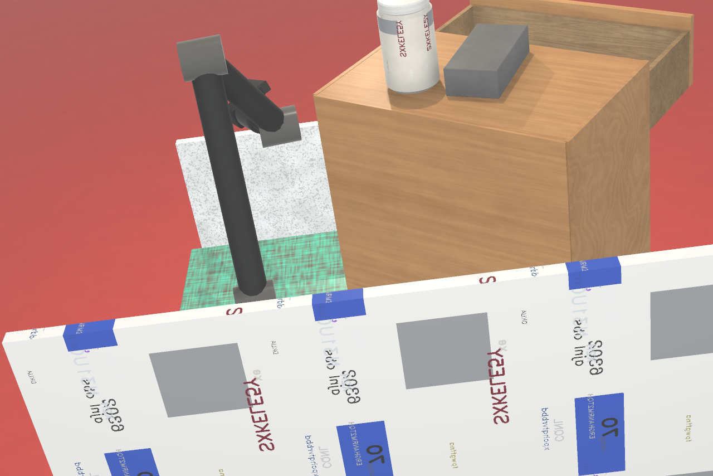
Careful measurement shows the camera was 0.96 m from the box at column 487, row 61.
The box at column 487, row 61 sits 0.96 m from the camera.
